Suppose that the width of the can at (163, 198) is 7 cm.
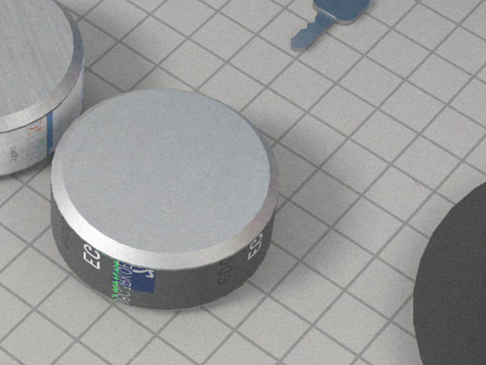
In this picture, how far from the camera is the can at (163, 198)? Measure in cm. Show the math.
Actual span = 7.0 cm (as stated)
Edge pixels: (50, 199), (277, 199)
Span in the image = 277 − 50 = 227 px
Focal length ≈ 1730 px
Depth = focal length × actual span / span in the image = 1730 × 7.0 / 227 = 53.3 cm
